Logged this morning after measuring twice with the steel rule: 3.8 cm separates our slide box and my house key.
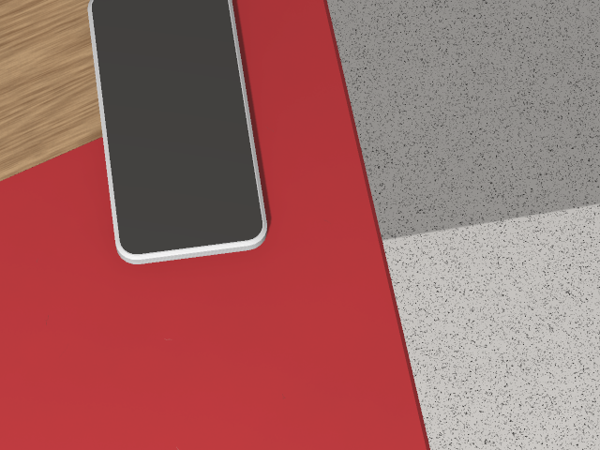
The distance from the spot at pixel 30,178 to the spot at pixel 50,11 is 8.9 cm.
